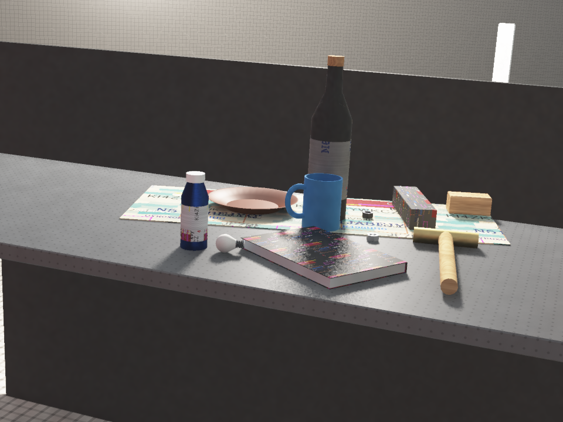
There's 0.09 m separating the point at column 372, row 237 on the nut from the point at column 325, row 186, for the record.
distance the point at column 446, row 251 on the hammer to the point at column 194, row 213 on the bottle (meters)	0.3
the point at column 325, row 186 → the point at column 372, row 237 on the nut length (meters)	0.09
